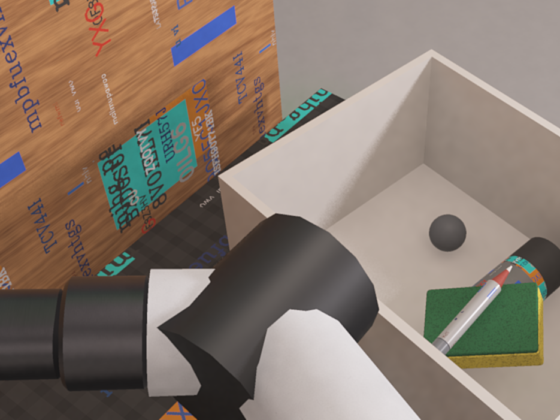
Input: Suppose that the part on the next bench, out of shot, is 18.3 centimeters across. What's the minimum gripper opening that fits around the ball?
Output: About 4.2 centimeters.
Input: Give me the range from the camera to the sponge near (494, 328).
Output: About 82.1 centimeters.
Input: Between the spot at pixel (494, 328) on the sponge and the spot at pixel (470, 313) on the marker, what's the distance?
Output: About 3 centimeters.
